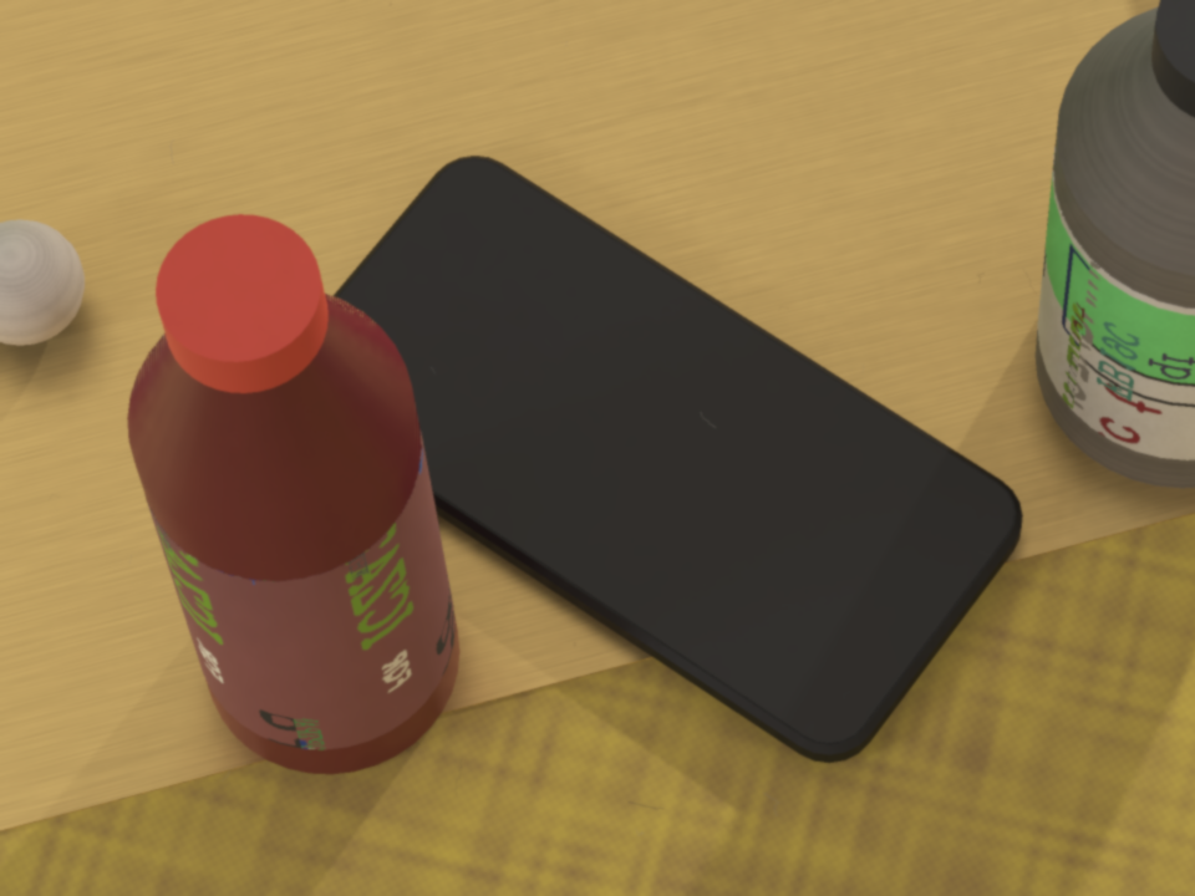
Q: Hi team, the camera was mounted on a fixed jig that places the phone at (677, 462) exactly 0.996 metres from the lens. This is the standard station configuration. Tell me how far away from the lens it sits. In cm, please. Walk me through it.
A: Depth = 99.6 cm (given)
No estimate is needed, so the answer is 99.6 cm.
